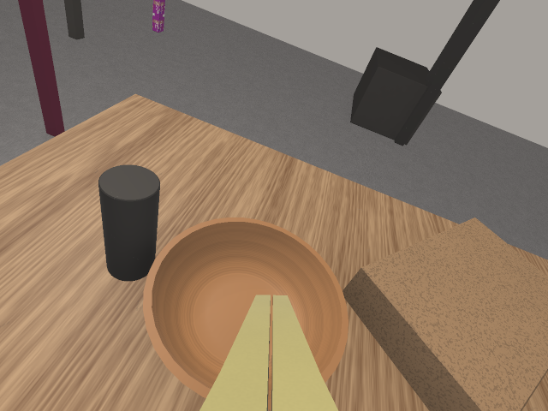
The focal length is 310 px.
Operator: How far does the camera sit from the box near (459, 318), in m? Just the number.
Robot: 0.151
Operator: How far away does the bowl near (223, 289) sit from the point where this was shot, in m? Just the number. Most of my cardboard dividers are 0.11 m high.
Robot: 0.15
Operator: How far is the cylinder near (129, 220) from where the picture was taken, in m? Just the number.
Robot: 0.117
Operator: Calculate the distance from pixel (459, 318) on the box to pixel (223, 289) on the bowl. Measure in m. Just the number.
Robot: 0.117
